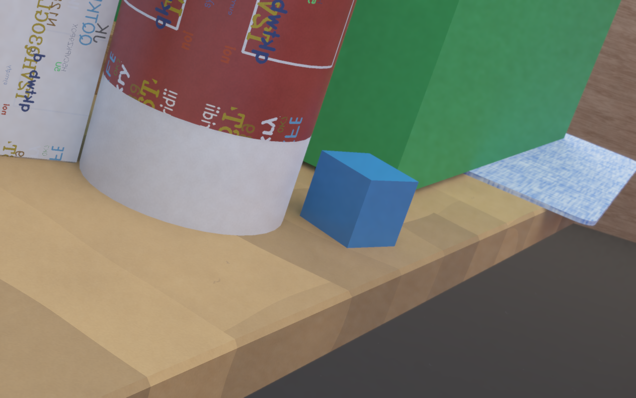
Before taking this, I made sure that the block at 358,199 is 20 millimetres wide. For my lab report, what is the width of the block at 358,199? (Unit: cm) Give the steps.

Actual size ≈ 2.0 cm, as given
Answer: 2.0 cm
